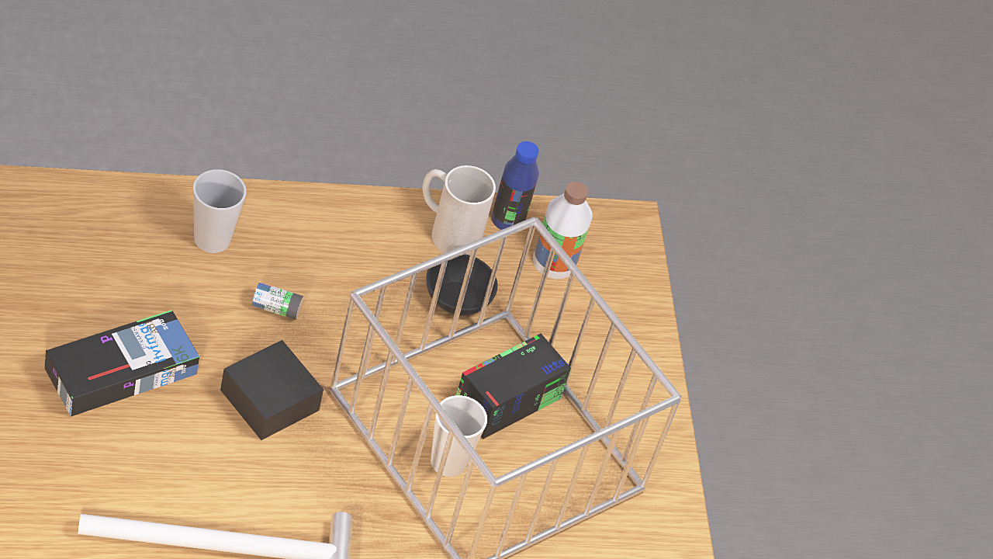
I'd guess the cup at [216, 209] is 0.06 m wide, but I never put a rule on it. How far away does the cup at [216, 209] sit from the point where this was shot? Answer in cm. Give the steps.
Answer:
Real size ≈ 6.1 cm
Edges: (194, 211), (240, 211)
Size in pixels = 240 − 194 = 46 px
Focal length ≈ 2590 px
Distance from the camera = focal length × real size / size in pixels = 2590 × 6.1 / 46 = 343.5 cm
